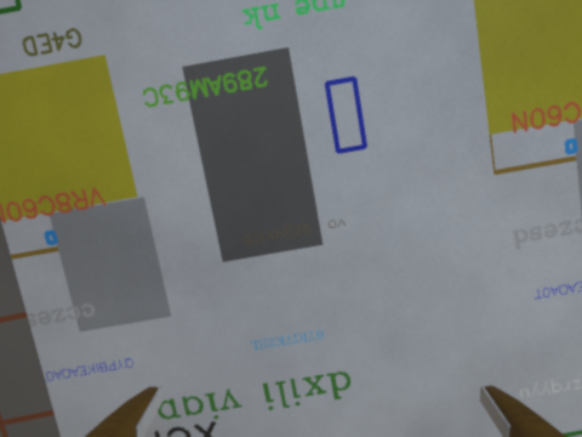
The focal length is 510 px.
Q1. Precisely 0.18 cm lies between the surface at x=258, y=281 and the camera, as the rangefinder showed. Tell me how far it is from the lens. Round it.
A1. I think there's been a mix-up: it looks like 0.18 m, not 0.18 cm.

